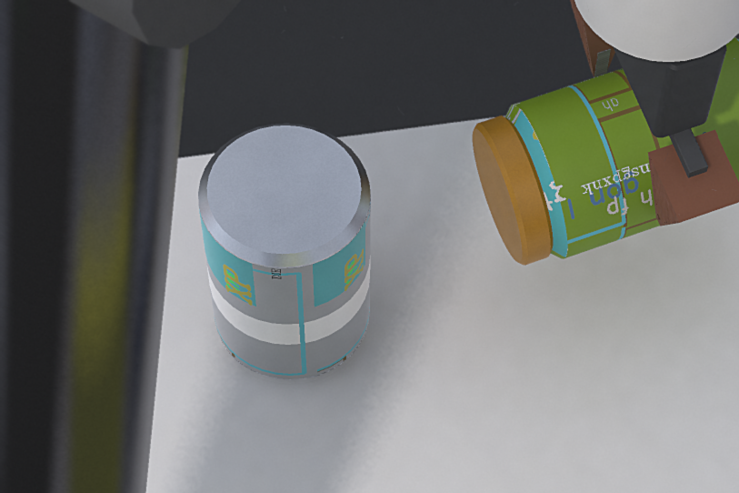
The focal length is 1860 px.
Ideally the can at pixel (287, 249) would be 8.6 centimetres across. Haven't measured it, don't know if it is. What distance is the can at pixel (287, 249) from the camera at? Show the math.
Actual size ≈ 7.1 cm
Edges: (205, 251), (369, 251)
Size in the image = 369 − 205 = 164 px
Distance from the camera = focal length × actual size / size in the image = 1860 × 7.1 / 164 = 80.5 cm
